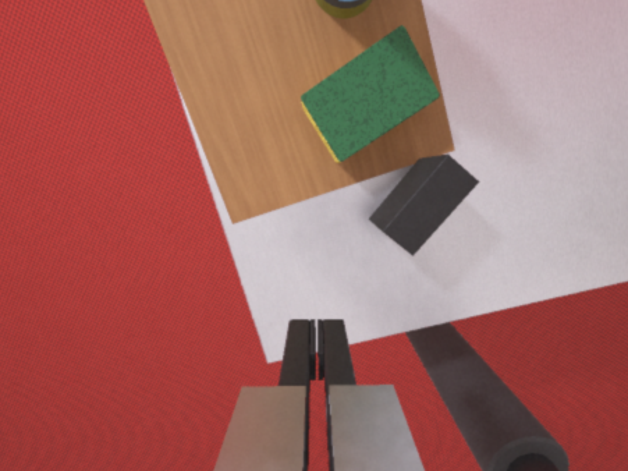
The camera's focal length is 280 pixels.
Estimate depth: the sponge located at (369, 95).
Its depth is about 21.2 centimeters.
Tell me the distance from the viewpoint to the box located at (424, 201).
Depth: 20.6 centimeters.
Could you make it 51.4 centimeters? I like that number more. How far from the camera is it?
Around 20.6 centimeters.
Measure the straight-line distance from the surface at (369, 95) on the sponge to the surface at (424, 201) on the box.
9.2 centimeters or so.
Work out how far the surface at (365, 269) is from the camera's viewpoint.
Its depth is about 28.2 centimeters.
